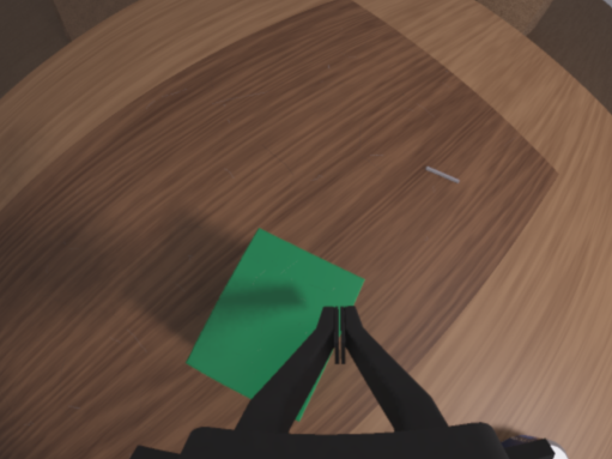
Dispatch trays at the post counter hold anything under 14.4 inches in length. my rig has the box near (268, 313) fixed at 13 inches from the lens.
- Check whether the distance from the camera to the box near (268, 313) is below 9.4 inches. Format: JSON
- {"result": false}
